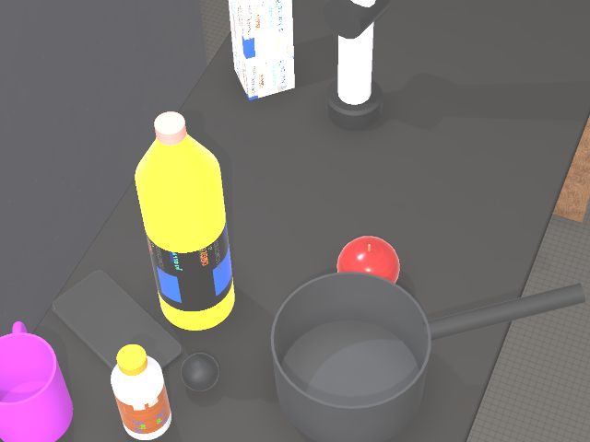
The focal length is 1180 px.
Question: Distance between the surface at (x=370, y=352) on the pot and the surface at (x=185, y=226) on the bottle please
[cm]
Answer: 28 centimeters

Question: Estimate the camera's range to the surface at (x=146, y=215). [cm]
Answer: 123 centimeters

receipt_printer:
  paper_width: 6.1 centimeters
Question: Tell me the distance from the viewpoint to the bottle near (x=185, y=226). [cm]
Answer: 122 centimeters

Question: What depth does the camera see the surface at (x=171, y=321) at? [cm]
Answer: 138 centimeters

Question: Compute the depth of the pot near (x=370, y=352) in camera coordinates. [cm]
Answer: 135 centimeters

